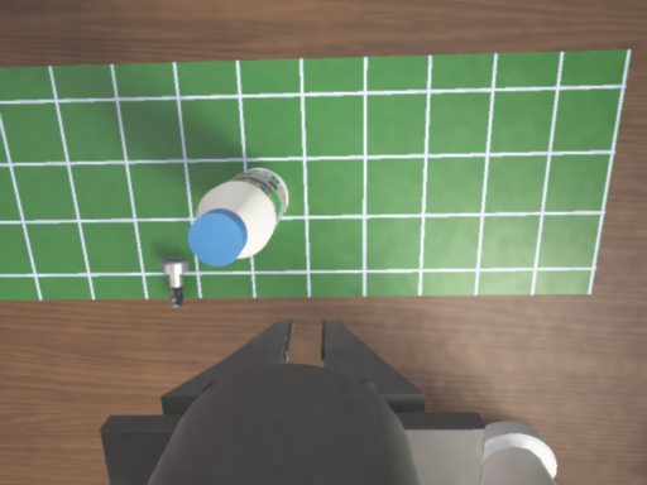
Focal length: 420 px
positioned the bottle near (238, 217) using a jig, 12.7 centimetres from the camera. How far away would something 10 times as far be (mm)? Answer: 1270 mm
